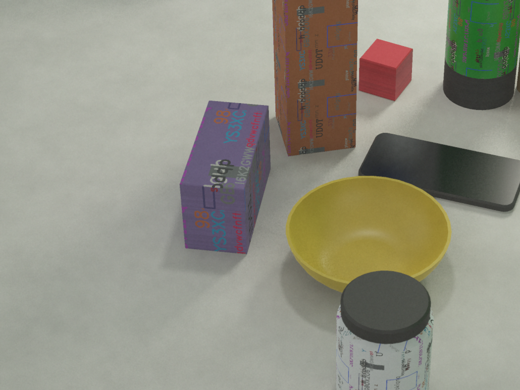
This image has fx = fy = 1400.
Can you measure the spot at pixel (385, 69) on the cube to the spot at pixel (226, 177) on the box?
27.6 cm
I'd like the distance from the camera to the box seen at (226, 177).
125.8 cm
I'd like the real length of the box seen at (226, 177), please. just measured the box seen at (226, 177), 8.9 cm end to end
8.9 cm
